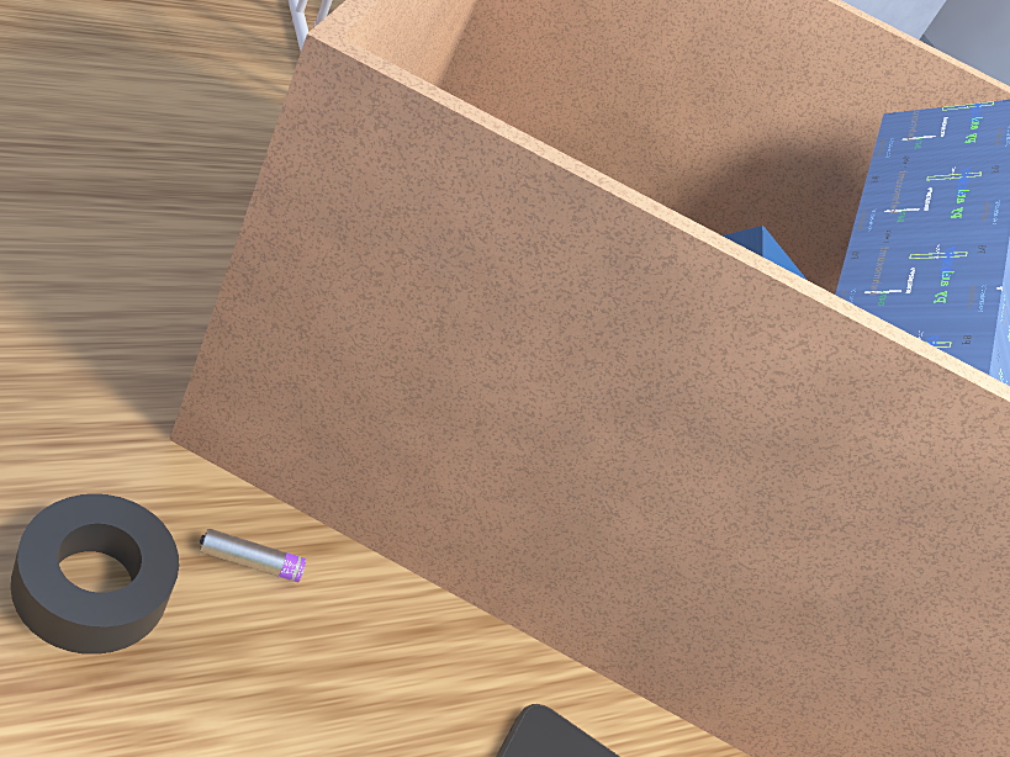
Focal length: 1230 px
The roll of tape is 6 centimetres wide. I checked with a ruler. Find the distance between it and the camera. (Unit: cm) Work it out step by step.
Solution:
Physical span ≈ 6.0 cm (as stated)
Edges: (18, 548), (168, 598)
Span in the image = sqrt((168 - 18)^2 + (598 - 548)^2) = 158 px
Distance = focal length * physical span / span in the image = 1230 * 6.0 / 158 = 46.7 cm
